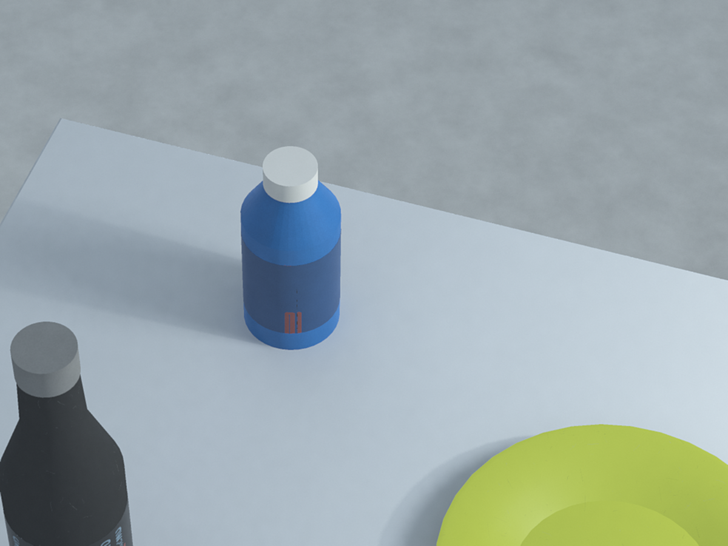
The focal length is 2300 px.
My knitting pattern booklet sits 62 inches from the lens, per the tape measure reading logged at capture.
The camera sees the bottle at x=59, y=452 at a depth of 41.6 inches.
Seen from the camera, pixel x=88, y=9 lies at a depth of 114 inches.
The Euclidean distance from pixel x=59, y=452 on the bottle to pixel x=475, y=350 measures 13.3 inches.
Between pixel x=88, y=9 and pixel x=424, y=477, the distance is 68.1 inches.
